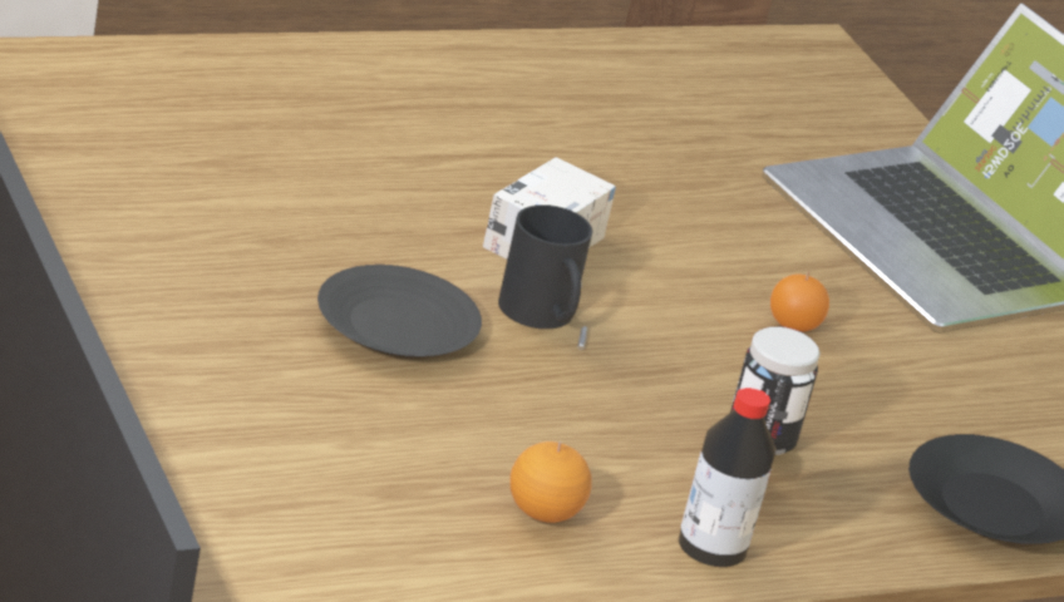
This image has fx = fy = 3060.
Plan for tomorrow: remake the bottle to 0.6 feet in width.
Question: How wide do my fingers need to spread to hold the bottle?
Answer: I'd say 0.2 feet.

